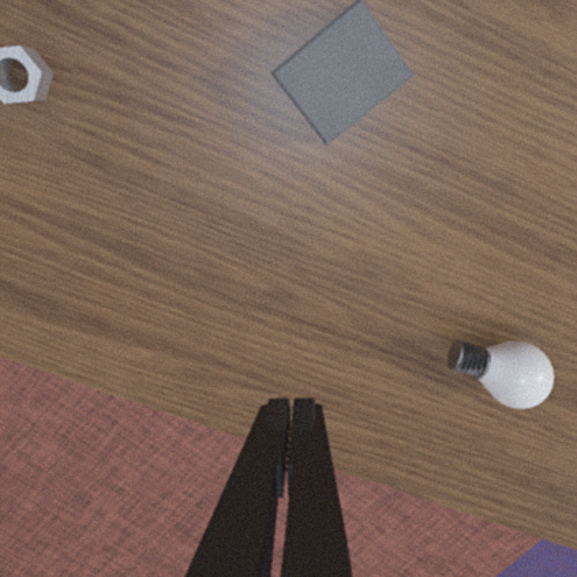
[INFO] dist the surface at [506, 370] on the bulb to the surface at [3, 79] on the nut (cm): 23.2
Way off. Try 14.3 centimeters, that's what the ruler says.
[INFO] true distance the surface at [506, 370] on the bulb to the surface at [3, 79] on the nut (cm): 14.3
